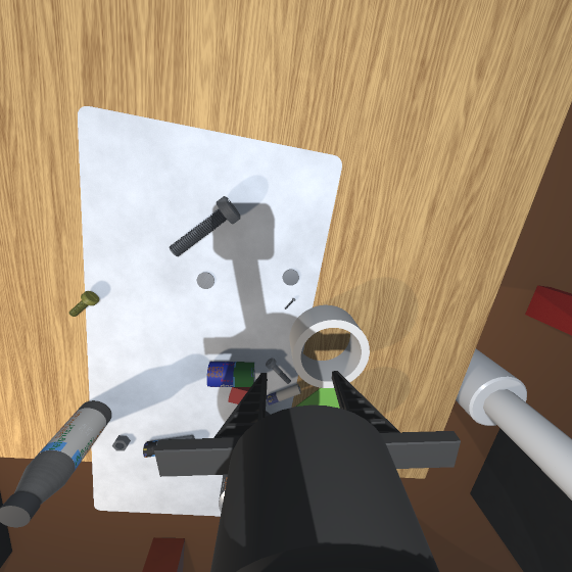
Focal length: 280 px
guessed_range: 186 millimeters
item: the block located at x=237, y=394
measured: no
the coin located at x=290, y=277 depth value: 358 millimeters
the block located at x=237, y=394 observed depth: 392 millimeters
